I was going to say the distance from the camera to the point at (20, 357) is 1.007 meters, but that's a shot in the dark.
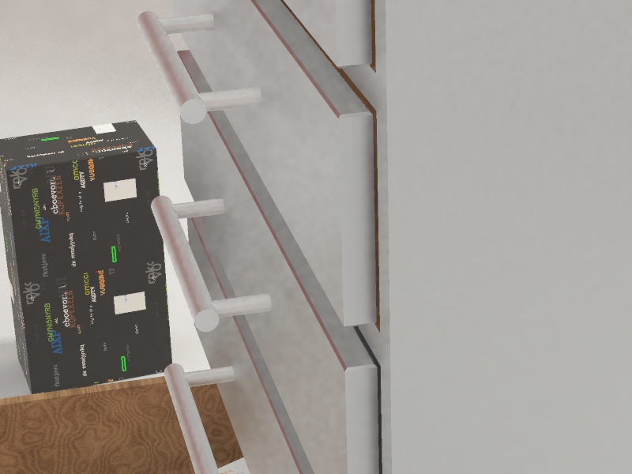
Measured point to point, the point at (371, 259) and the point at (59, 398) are 0.469 meters apart.
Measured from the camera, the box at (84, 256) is 1.137 meters away.
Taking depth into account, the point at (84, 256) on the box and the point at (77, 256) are 0.006 meters apart.
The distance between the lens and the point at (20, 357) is 1.201 meters.
